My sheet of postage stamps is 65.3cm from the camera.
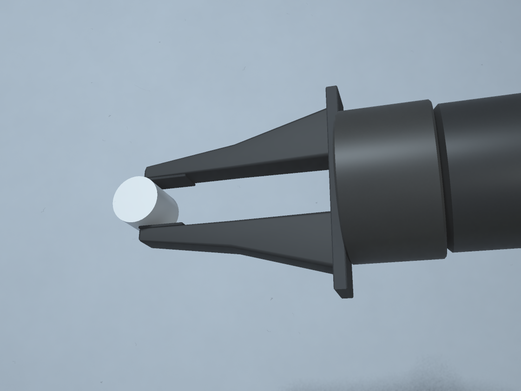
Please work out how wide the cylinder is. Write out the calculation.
Depth ≈ 29.1 cm
Edge pixels: (119, 186), (164, 223)
Size in the image = sqrt((164 - 119)^2 + (223 - 186)^2) = 58 px
Focal length ≈ 560 px
Actual size = depth * size in the image / focal length = 29.1 * 58 / 560 = 3.0 cm
